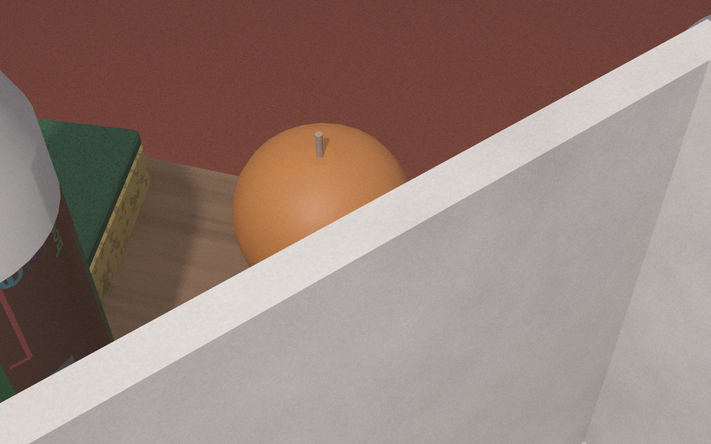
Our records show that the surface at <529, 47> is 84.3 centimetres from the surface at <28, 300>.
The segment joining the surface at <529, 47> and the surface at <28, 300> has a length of 84.3 centimetres.
